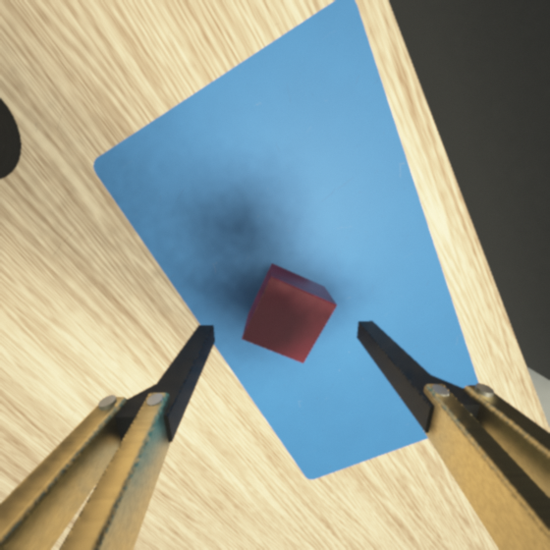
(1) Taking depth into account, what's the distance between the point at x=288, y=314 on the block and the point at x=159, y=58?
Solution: 19.4 centimetres.
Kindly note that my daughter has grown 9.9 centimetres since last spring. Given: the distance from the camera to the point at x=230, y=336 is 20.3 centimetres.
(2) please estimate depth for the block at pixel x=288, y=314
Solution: 15.1 centimetres.
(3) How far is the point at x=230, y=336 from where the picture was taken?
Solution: 20.3 centimetres.
